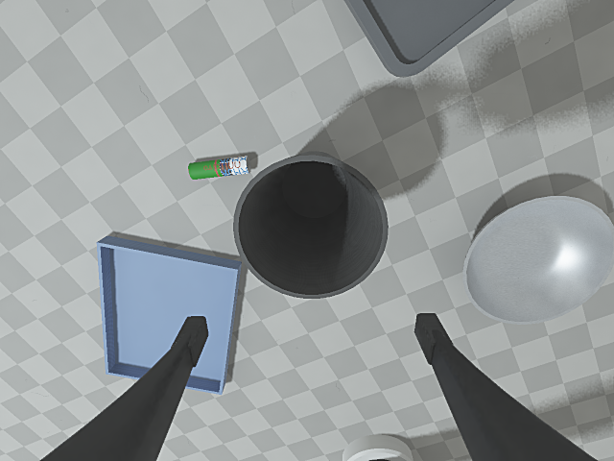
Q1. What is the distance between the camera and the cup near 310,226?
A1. Around 27 centimetres

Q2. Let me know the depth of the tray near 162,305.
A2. Around 32.9 centimetres

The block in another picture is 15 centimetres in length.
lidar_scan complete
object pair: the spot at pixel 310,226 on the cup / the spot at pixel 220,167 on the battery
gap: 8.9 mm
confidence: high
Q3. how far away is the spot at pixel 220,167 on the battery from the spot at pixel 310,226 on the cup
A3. It looks closer to 8.9 centimetres, so I'd double-check that 8.9 mm.

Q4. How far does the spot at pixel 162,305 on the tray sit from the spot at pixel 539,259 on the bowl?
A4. Around 37.1 centimetres

